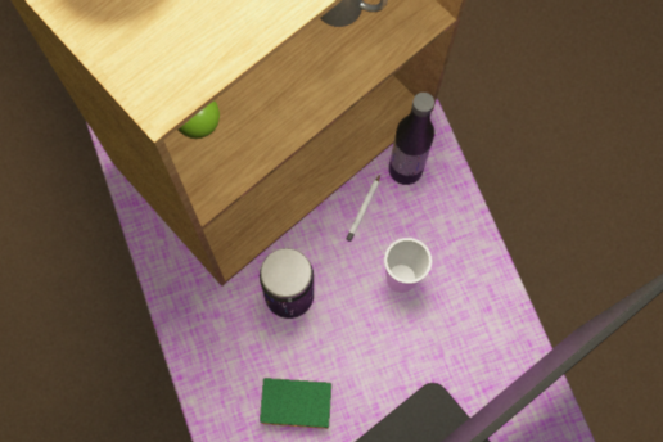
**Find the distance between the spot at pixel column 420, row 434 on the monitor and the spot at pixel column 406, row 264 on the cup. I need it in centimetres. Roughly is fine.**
28 centimetres.

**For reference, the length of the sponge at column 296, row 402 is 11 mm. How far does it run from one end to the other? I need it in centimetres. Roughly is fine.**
11 mm can't be right. It looks like about 11 centimetres.

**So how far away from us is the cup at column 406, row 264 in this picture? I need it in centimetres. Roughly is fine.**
126 centimetres.

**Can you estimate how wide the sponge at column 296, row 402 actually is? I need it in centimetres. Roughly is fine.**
7 centimetres.

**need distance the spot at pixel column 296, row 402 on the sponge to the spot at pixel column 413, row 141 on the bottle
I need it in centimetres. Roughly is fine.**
44 centimetres.

